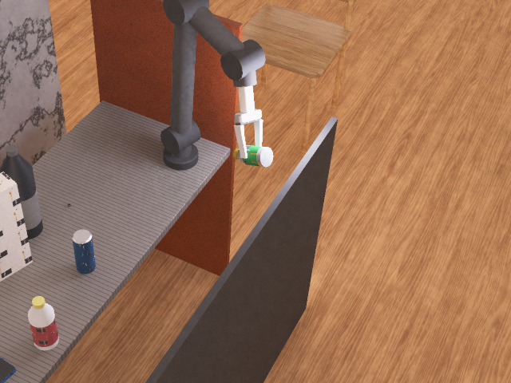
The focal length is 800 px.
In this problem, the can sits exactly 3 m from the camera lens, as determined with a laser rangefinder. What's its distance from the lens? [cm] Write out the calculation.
Depth = 300.0 cm (your figure)
No estimate is needed, so the answer is 300.0 cm.
